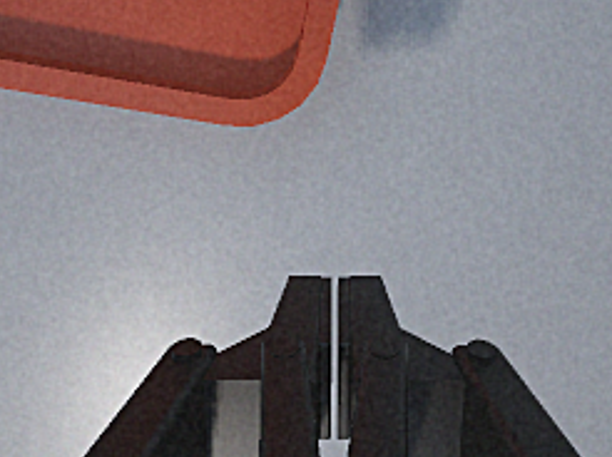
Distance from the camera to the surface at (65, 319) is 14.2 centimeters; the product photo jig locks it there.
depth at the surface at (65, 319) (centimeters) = 14.2
